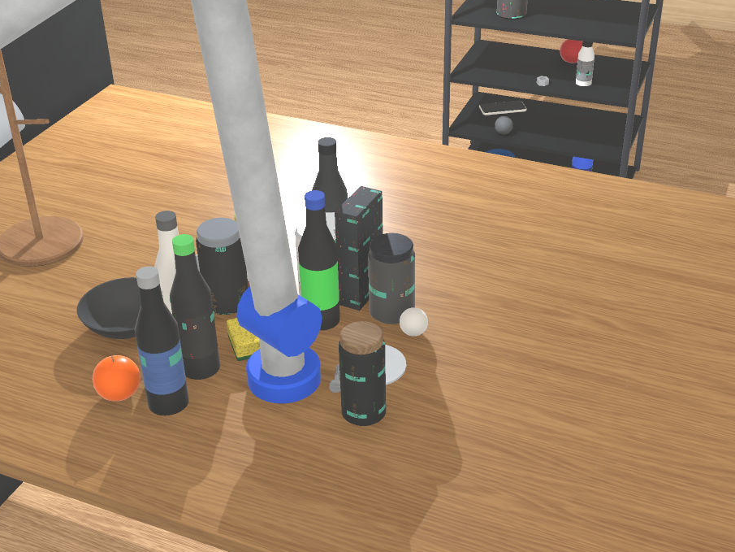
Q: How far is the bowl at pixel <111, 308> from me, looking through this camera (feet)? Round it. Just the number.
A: 6
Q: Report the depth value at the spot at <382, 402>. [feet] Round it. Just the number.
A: 5
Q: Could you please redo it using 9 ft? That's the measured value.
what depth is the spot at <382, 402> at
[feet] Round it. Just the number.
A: 9
